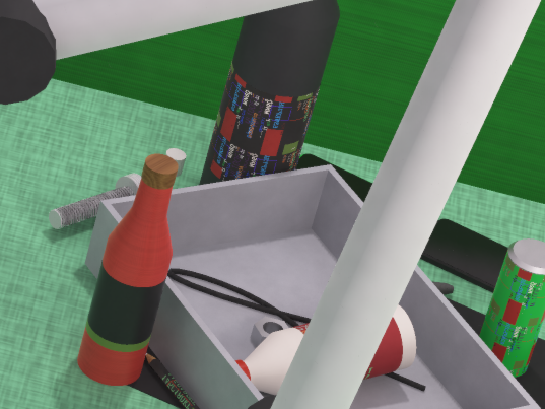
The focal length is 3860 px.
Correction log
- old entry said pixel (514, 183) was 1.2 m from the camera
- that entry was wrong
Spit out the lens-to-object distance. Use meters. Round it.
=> I'd estimate 4.2 m.
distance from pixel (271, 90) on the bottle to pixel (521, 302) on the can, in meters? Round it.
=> I get 0.3 m.
